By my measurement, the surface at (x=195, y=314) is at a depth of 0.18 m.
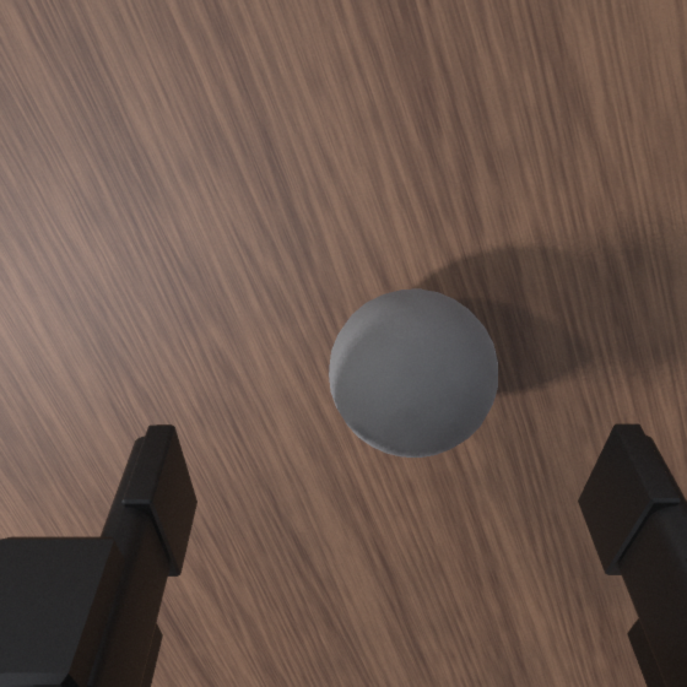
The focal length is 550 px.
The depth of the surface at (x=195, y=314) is 0.18 m.
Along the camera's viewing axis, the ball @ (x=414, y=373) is 0.12 m out.
